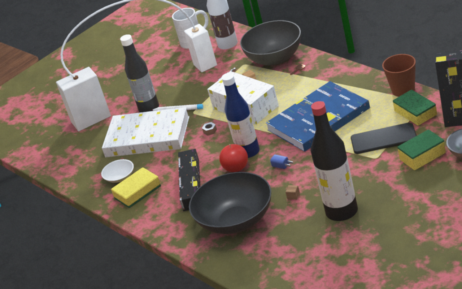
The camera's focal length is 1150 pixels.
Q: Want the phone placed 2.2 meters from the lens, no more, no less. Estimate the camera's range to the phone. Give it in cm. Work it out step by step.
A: True size ~ 15.6 cm
Opposite edges: (352, 144), (414, 131)
Size in pixels = sqrt((414 - 352)**2 + (144 - 131)**2) = 63 px
Distance = focal length * true size / size in pixels = 1150 * 15.6 / 63 = 284.8 cm
